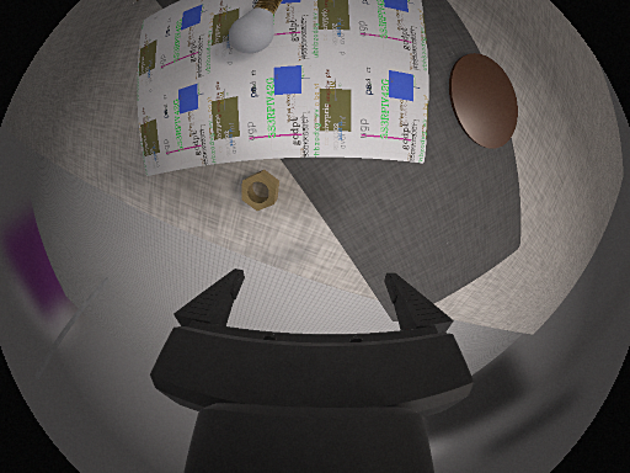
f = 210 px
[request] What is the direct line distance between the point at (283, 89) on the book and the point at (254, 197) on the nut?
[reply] About 82 mm.
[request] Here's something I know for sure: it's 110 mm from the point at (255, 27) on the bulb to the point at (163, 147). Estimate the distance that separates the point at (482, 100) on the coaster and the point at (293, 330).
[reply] I get 1827 mm.
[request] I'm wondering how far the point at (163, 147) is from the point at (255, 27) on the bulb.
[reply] 110 mm
